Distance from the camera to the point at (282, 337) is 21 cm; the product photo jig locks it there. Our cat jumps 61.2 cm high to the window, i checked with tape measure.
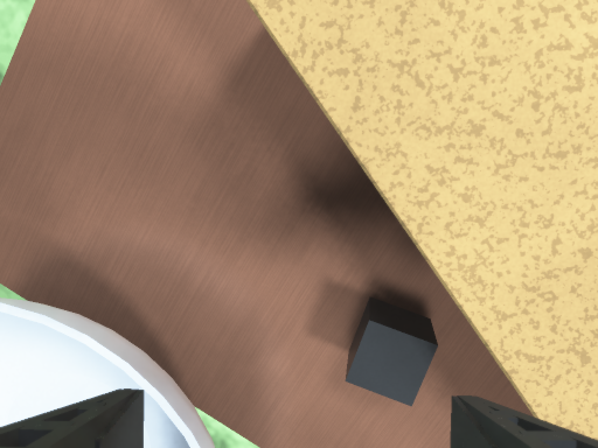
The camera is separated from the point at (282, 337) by 21 cm.
